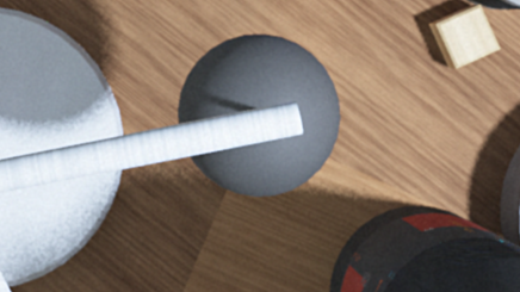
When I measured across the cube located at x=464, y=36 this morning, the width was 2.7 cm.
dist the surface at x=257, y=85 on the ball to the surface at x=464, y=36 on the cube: 21.6 cm.
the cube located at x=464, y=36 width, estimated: 2.7 cm.
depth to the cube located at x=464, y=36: 101.3 cm.
